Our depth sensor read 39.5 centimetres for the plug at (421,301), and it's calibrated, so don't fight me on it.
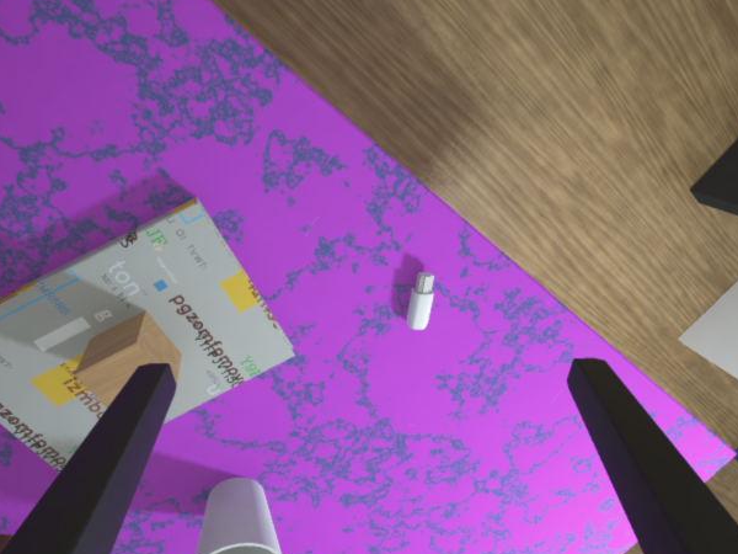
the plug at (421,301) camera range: 39.5 centimetres.
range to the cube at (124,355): 30.2 centimetres.
